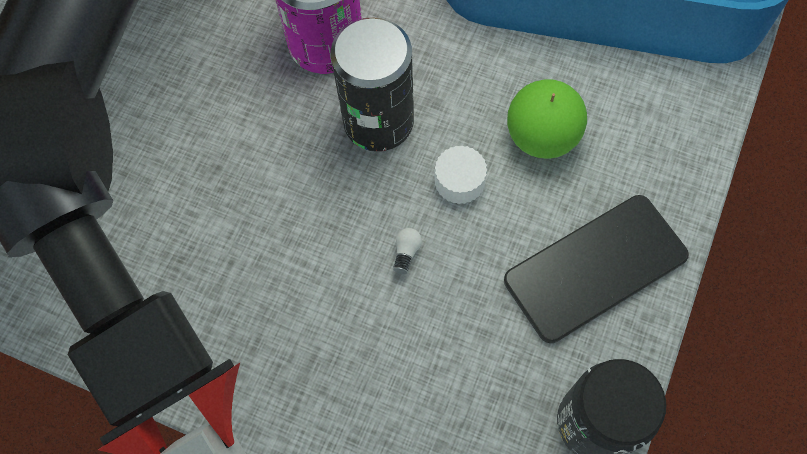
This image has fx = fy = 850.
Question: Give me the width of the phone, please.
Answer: Approx. 73 millimeters

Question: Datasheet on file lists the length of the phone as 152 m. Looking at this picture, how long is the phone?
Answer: I think there's been a mix-up: it looks like 152 millimeters, not 152 m.

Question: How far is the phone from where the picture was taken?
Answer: Approx. 726 millimeters

